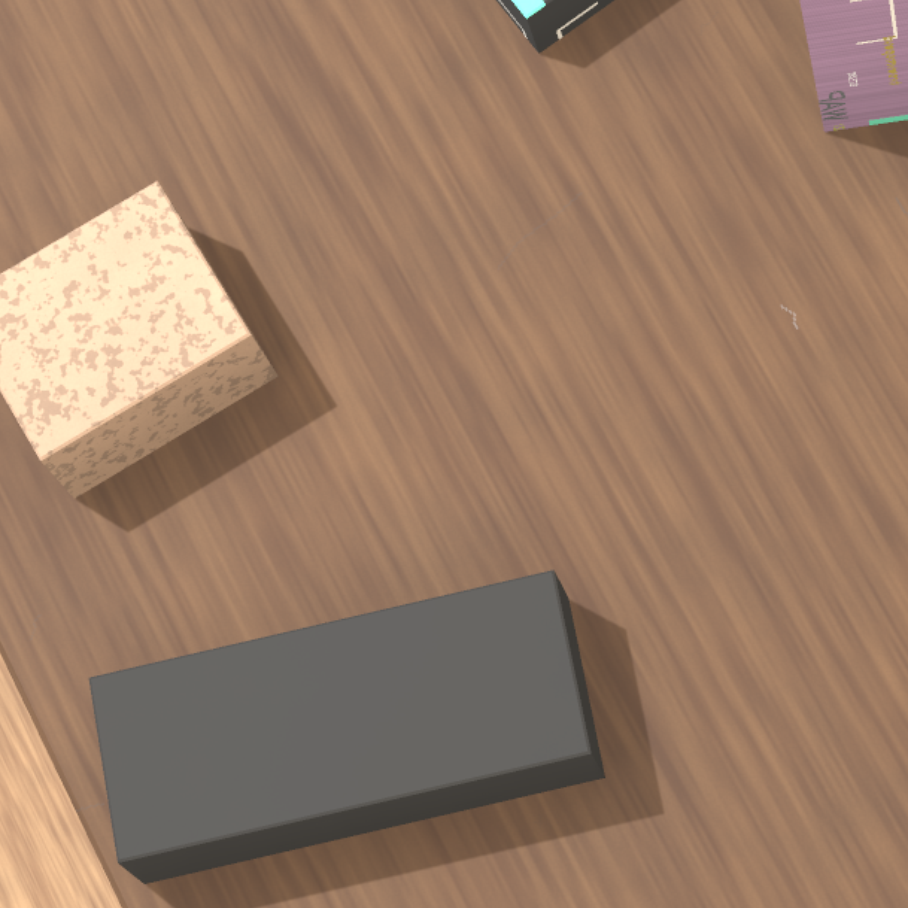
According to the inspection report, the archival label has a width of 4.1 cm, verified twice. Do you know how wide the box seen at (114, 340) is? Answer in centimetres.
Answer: 7.4 cm
